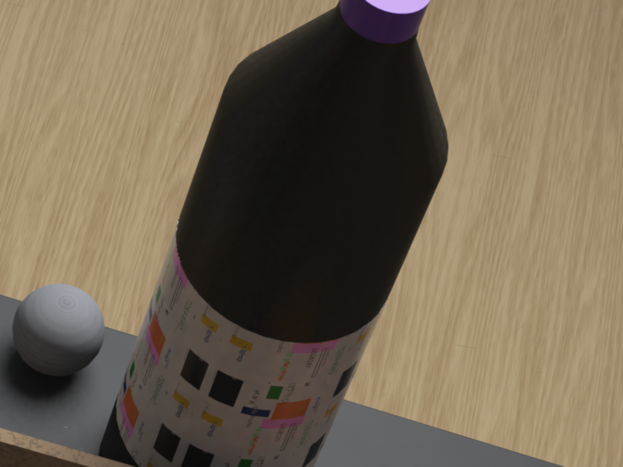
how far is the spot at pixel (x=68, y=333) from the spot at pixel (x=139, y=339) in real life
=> About 0.07 m
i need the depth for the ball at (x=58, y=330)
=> About 1.3 m
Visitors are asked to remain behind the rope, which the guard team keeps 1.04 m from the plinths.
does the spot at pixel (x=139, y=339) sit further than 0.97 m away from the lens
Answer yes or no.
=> Yes
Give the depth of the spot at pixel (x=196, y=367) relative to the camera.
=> About 1.2 m
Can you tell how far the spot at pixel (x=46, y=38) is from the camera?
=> About 2.43 m
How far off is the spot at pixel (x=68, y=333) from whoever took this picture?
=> About 1.31 m
